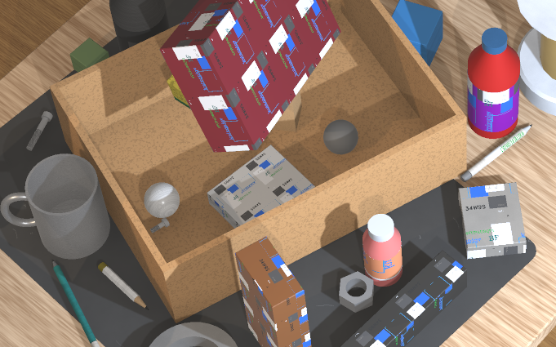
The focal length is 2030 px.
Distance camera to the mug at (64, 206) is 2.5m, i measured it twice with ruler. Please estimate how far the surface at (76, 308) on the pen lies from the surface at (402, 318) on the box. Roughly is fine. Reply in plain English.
Straight-line distance, the surface at (76, 308) on the pen to the surface at (402, 318) on the box: 0.4m.

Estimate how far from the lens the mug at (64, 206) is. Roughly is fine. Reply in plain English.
Seen from the camera, the mug at (64, 206) lies at a depth of 2.5m.

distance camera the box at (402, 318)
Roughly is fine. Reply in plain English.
The distance from the camera to the box at (402, 318) is 2.3m.

